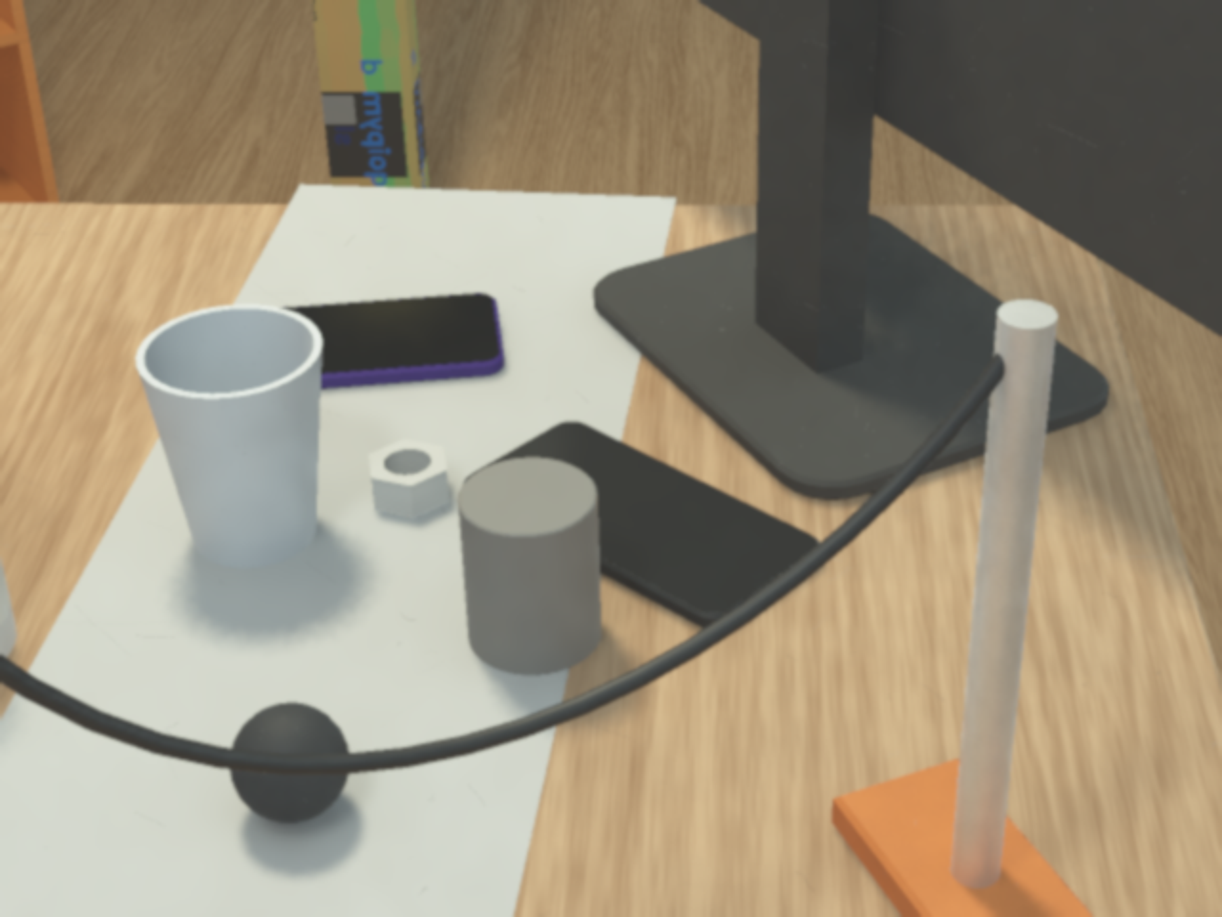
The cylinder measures 5.1 cm across.
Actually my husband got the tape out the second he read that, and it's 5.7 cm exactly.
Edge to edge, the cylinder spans 5.7 cm.
